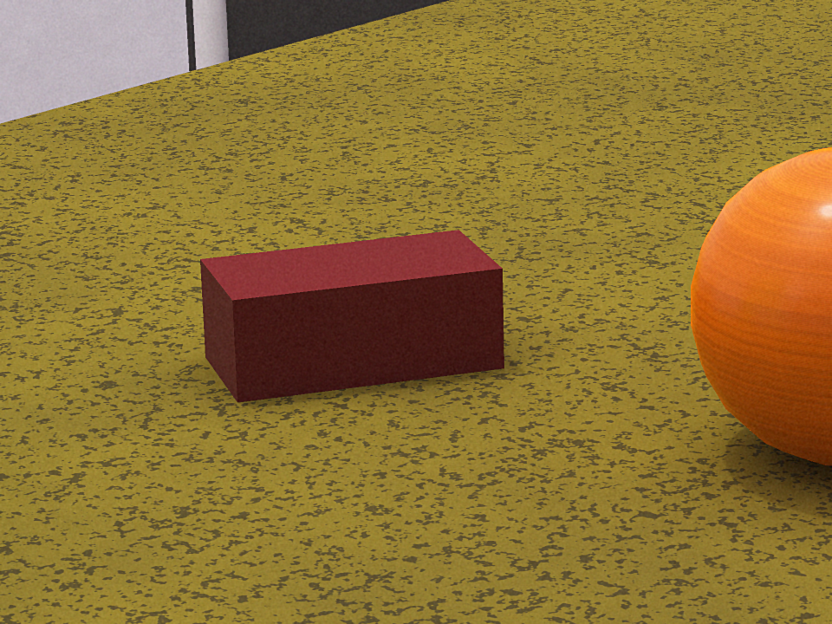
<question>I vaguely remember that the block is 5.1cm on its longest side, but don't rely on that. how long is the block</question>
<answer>Around 7.1cm.</answer>
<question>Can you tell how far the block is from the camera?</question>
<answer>Around 62.6cm.</answer>
